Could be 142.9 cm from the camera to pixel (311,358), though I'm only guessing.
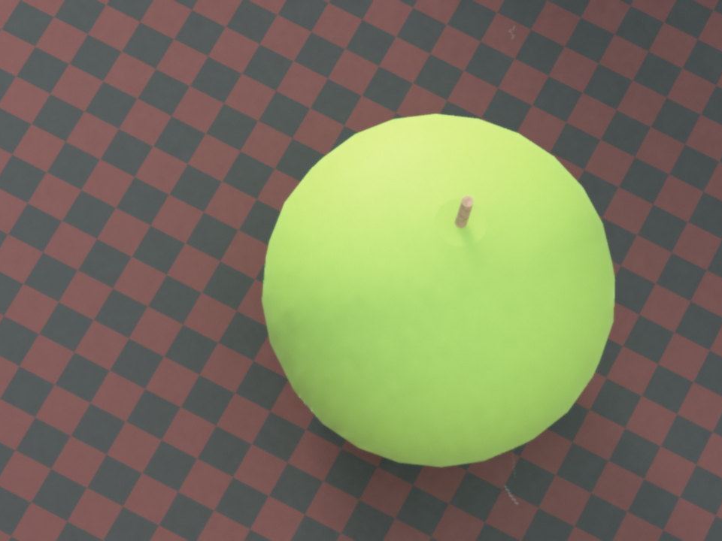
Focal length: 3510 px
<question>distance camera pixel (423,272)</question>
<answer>69.5 cm.</answer>
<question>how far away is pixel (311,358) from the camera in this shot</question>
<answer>70.8 cm.</answer>
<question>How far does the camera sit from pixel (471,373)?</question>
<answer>69.8 cm.</answer>
